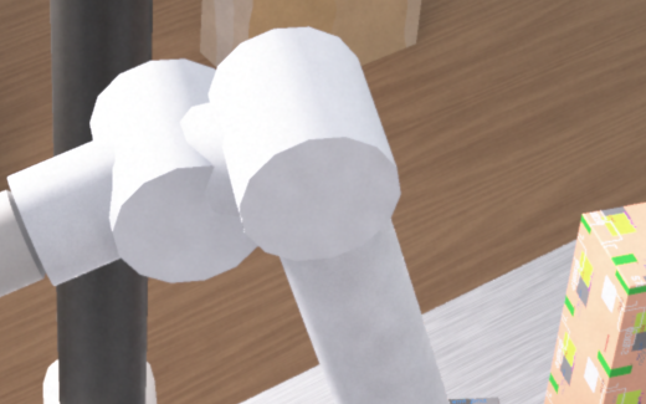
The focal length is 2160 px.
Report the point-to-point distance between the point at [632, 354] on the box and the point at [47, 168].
About 0.475 m.
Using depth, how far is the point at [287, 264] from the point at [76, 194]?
0.097 m
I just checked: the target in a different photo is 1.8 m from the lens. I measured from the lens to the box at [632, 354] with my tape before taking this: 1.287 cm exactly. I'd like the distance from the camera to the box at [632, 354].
It looks closer to 1.287 m, so I'd double-check that 1.287 cm.
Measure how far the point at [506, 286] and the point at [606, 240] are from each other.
Close to 0.289 m.
